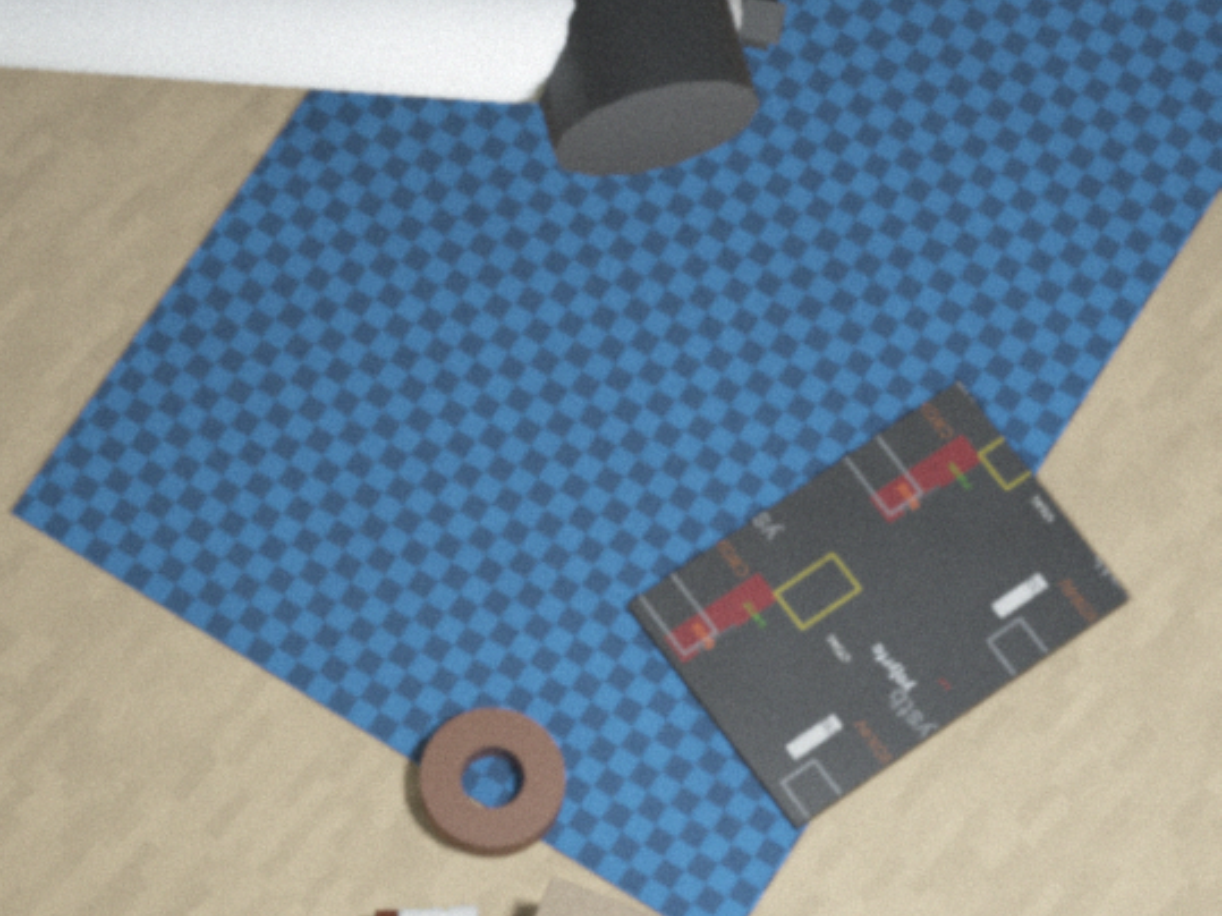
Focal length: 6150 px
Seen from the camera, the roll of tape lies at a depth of 2.99 meters.
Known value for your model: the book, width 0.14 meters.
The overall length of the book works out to 0.2 meters.
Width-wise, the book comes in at 0.14 meters.
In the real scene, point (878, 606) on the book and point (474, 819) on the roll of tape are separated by 0.23 meters, point to point.
